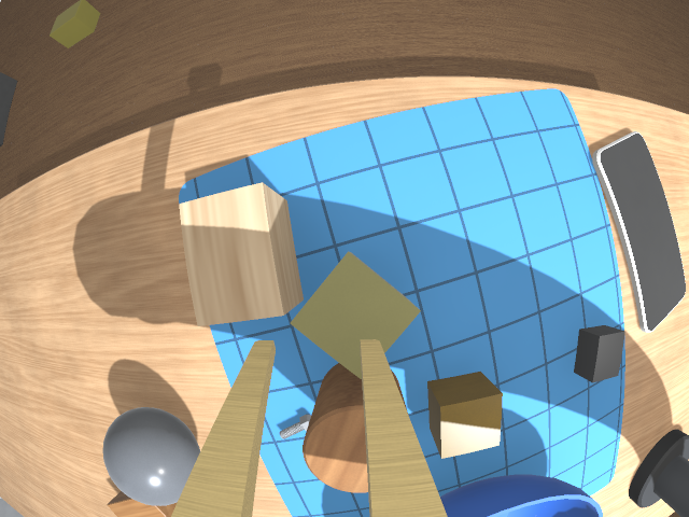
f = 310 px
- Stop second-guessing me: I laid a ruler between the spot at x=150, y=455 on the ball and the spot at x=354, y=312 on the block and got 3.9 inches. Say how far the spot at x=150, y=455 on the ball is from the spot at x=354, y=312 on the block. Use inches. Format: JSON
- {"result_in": 3.9}
